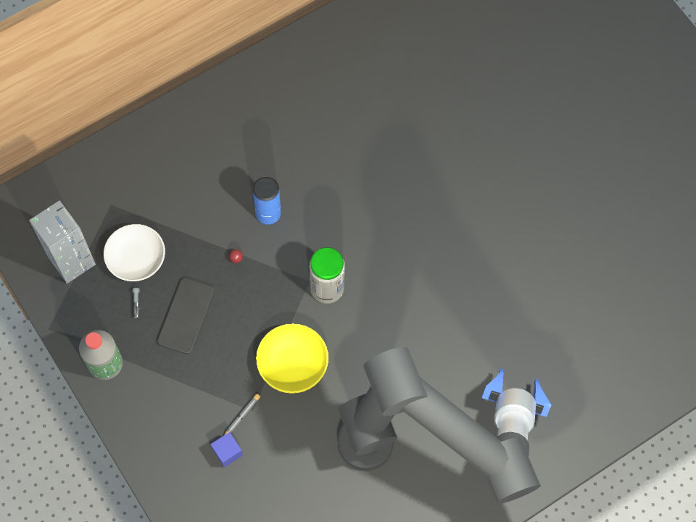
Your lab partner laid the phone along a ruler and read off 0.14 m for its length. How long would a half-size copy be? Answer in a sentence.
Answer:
It works out to 0.07 m.
